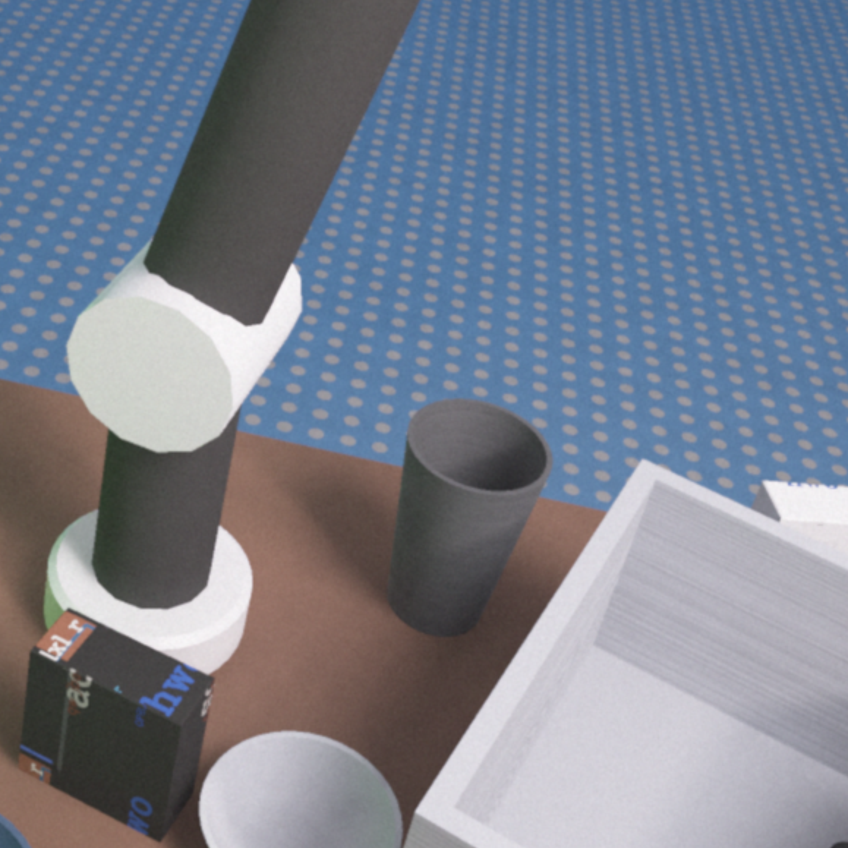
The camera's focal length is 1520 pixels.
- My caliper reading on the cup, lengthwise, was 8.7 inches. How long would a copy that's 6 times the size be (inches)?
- 52.2 inches
